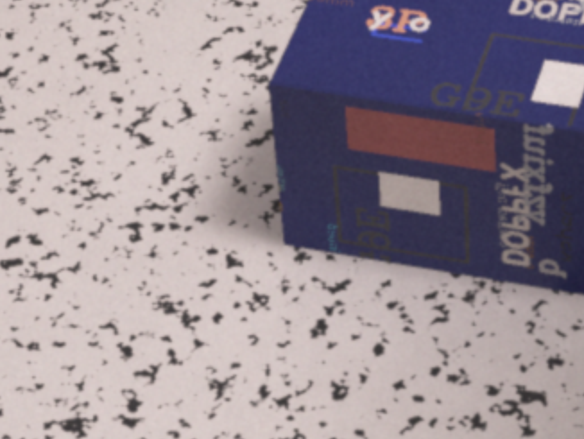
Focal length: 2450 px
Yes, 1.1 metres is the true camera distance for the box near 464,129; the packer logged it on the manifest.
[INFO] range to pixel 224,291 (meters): 1.17
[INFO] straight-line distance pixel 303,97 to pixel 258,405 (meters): 0.14
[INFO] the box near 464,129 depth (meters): 1.1
